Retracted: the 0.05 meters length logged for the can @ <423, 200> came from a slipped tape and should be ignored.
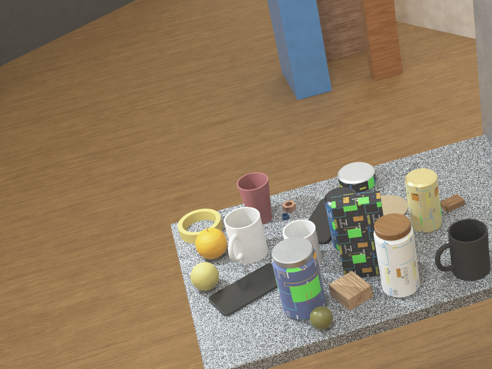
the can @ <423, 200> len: 0.13 meters
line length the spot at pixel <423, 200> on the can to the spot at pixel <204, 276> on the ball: 0.46 meters
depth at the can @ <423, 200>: 1.85 meters
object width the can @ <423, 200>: 0.07 meters
